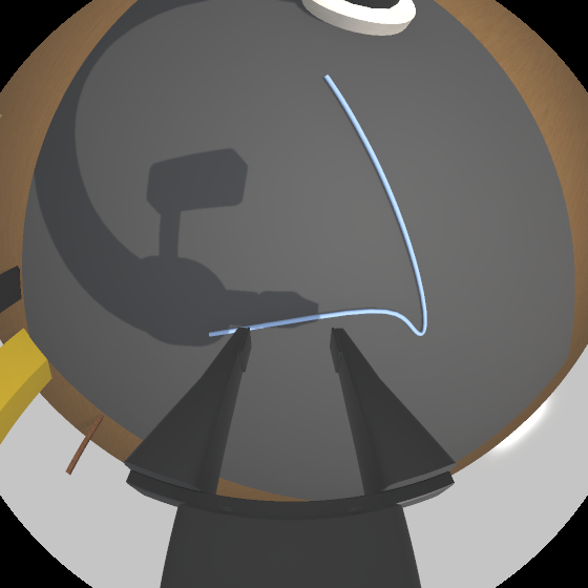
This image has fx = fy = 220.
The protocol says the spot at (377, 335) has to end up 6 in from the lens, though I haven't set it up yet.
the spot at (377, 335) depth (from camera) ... 7 in
